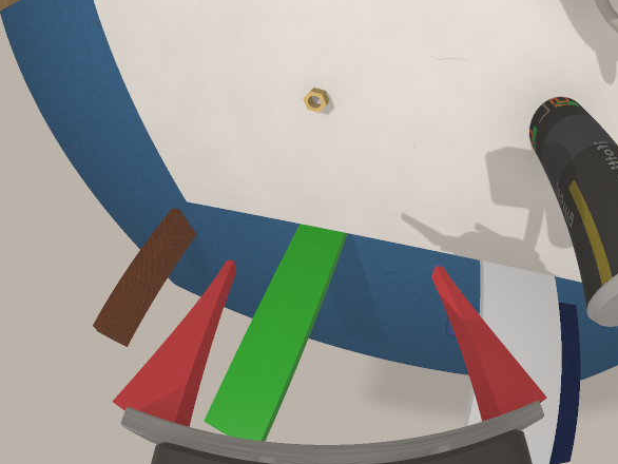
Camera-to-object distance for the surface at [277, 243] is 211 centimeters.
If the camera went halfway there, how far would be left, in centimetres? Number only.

105.5

